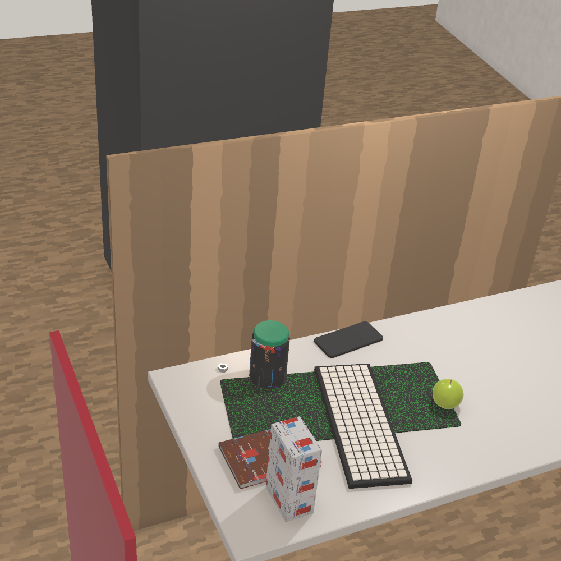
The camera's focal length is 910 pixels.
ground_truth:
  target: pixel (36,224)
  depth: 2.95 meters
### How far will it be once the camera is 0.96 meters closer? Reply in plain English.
That comes to 1.99 meters.

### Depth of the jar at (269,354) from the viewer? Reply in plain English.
The distance between the lens and the jar at (269,354) is 1.44 meters.

